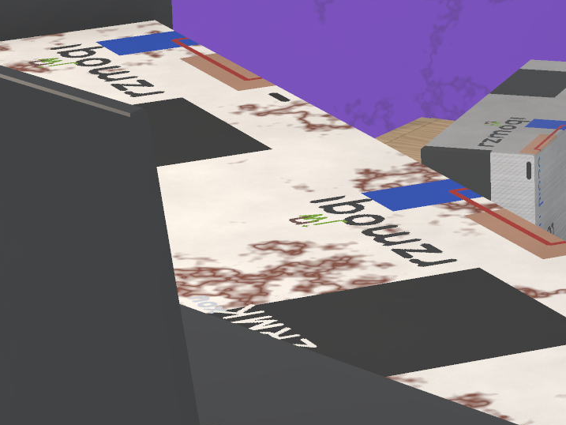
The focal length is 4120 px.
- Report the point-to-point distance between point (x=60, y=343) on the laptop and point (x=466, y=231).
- About 0.55 m apart.
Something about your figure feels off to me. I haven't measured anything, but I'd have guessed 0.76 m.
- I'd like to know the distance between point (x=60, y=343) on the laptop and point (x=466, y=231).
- That's roughly 0.55 m.
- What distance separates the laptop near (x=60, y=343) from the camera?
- Approximately 1.63 m.
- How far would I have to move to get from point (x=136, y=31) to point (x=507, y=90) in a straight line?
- They're about 0.24 m apart.
